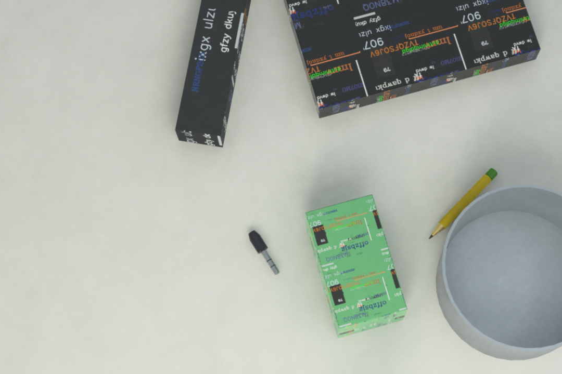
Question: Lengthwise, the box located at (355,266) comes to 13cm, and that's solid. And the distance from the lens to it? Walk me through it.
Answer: Physical span ≈ 13.0 cm, as given
Opposite edges: (337, 203), (373, 328)
Span in the image = √((373 − 337)² + (328 − 203)²) = 130 px
Focal length ≈ 1250 px
Distance = focal length × physical span / span in the image = 1250 × 13.0 / 130 = 125.0 cm
